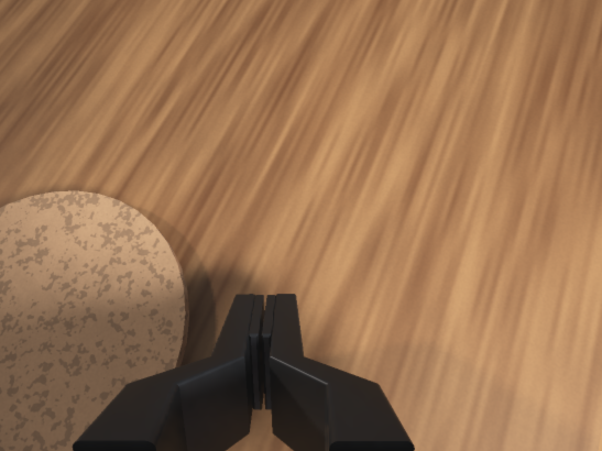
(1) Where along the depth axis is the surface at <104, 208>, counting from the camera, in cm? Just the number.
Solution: 15.1
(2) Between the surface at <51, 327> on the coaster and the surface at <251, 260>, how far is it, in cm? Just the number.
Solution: 6.1
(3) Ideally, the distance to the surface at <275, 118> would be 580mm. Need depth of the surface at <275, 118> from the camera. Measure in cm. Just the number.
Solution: 16.4
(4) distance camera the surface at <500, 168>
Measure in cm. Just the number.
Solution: 14.9
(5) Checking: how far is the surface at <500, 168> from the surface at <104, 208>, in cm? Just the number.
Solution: 12.6
